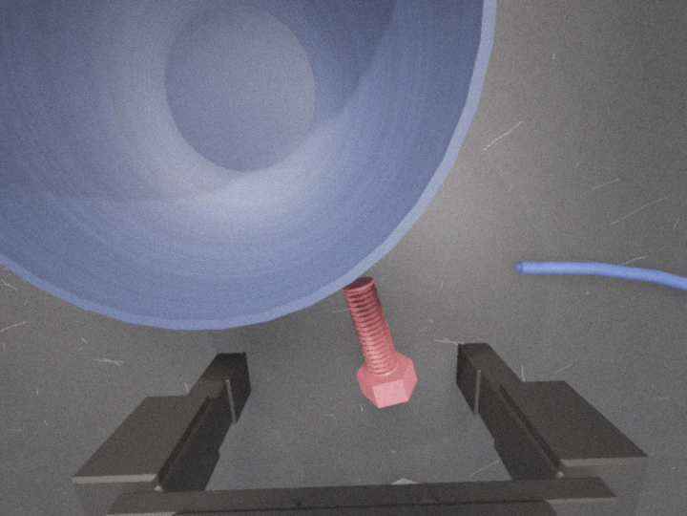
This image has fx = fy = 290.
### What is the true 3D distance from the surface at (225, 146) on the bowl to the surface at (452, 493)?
148 millimeters.

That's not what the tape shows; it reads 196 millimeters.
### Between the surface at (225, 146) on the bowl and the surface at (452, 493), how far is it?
196 millimeters.

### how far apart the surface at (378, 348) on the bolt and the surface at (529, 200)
133 millimeters.

